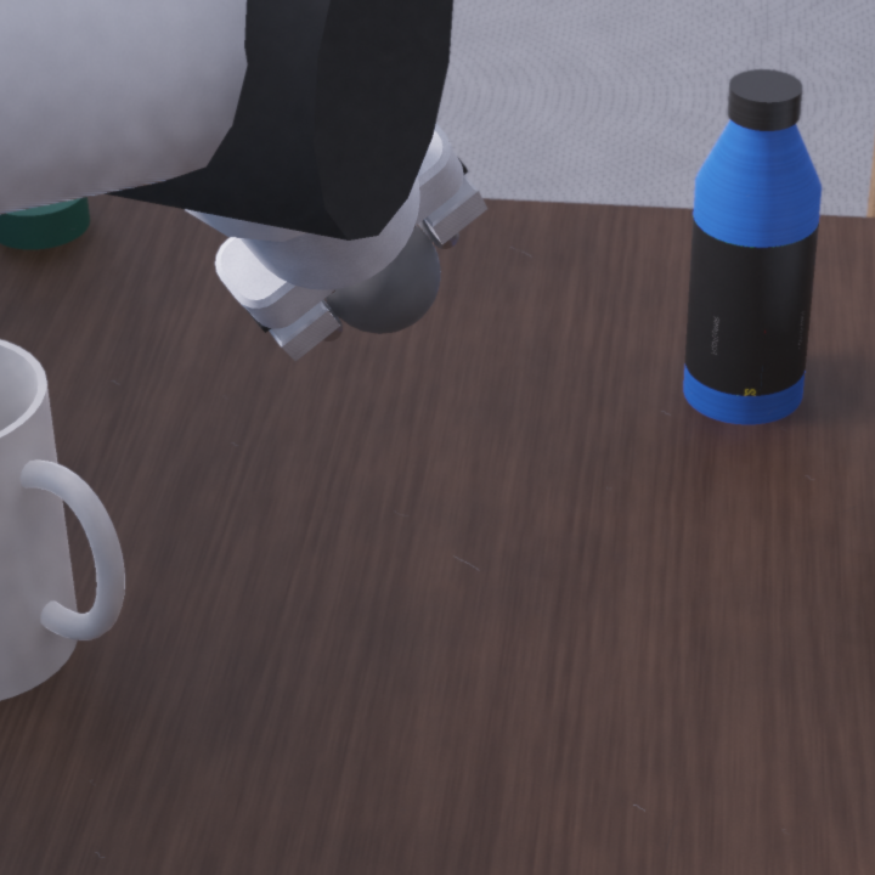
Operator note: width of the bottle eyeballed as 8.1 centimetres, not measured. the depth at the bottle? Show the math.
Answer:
Physical size ≈ 5.2 cm
Endpoints: (692, 242), (816, 251)
Size in pixels = √((816 - 692)² + (251 - 242)²) = 124 px
Focal length ≈ 2320 px
Depth = focal length · physical size / size in pixels = 2320 · 5.2 / 124 = 97.3 cm
